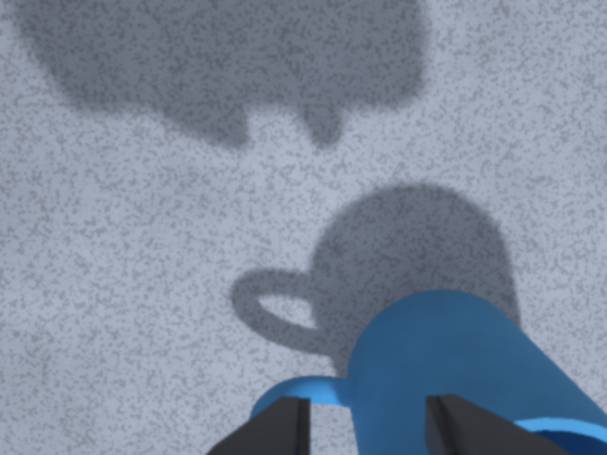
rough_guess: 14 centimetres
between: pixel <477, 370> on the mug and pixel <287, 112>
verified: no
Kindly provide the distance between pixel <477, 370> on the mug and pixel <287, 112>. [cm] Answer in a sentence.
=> Between pixel <477, 370> on the mug and pixel <287, 112>, the distance is 11.6 centimetres.
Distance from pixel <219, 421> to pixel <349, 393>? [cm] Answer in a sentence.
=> As the crow flies, pixel <349, 393> to pixel <219, 421> is 6.3 centimetres.
